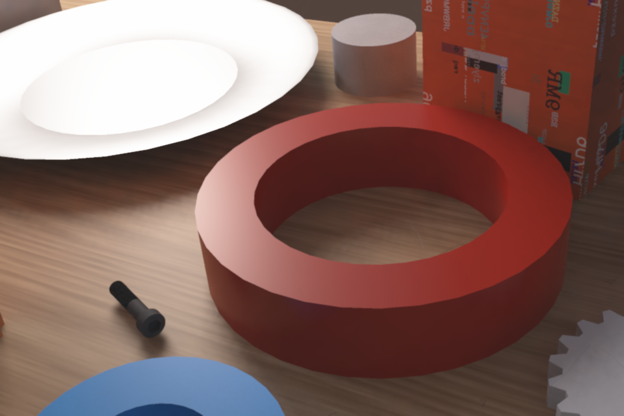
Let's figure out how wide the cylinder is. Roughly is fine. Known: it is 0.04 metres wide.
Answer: No need to estimate: it's 0.04 metres.
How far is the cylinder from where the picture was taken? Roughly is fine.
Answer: 0.4 metres from the camera.
